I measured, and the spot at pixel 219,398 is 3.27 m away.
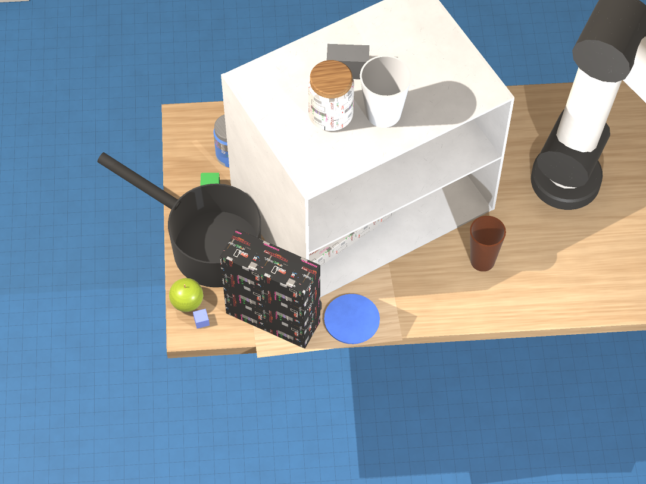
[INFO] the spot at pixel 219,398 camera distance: 3.27 m
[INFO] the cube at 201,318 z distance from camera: 2.68 m
